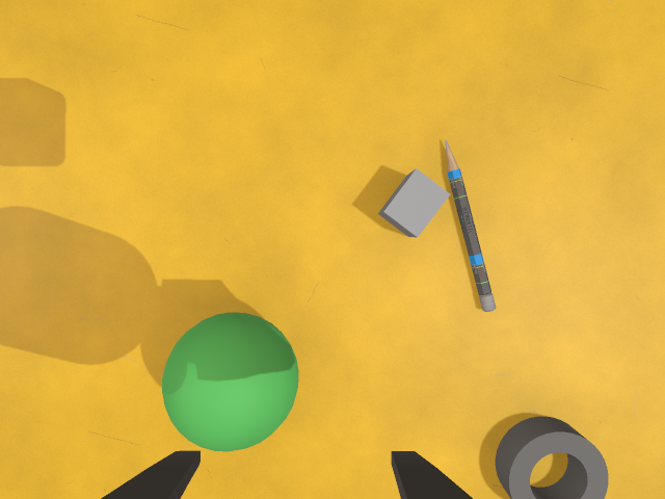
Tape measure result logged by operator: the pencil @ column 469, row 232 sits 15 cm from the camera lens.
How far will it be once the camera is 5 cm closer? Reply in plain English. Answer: That comes to 10 cm.
